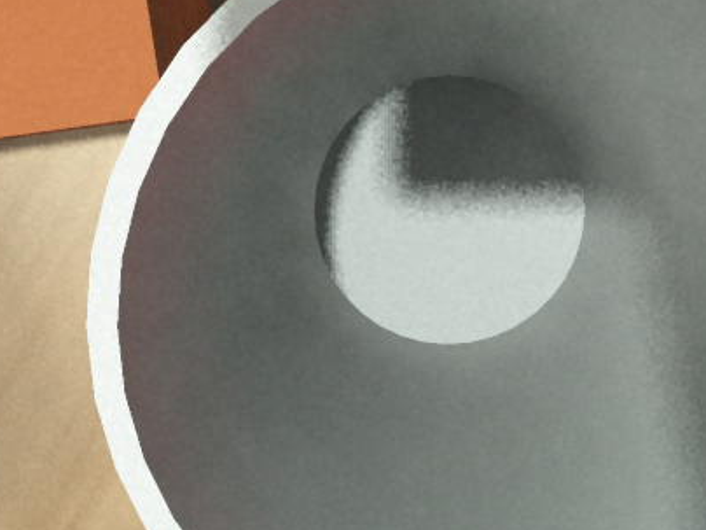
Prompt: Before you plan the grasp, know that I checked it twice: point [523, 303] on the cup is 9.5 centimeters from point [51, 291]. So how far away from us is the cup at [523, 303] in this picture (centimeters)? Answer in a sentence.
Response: That's 20.9 cm.

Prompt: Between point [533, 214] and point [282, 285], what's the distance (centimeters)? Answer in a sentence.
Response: It comes to 5.9 cm.

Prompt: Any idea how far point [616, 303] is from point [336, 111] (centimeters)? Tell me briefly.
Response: 5.8 cm

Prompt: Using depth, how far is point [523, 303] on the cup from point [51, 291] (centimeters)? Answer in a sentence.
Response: It comes to 9.5 cm.

